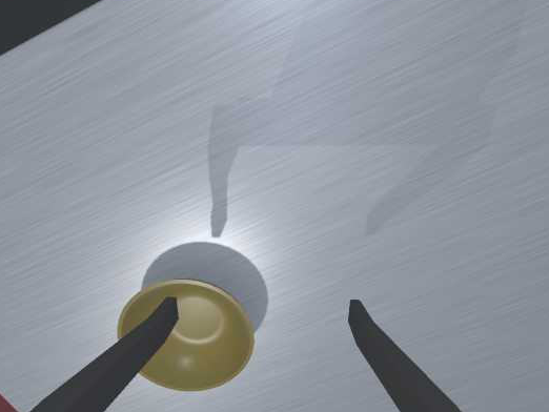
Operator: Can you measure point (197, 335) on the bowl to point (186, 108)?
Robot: 17.8 centimeters
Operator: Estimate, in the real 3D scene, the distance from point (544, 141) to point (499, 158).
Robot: 3.3 centimeters
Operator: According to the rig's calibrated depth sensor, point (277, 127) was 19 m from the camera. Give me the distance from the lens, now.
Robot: About 18.8 centimeters, going by the photo. Is 19 m a typo?
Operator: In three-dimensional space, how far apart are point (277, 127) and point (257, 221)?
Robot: 6.9 centimeters
